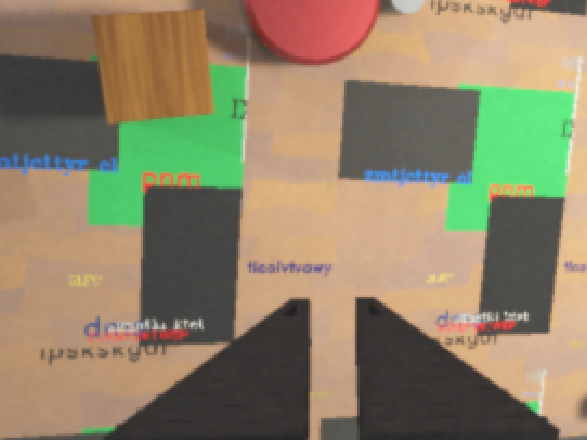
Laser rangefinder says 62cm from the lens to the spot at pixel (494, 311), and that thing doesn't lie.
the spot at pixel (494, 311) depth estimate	62cm
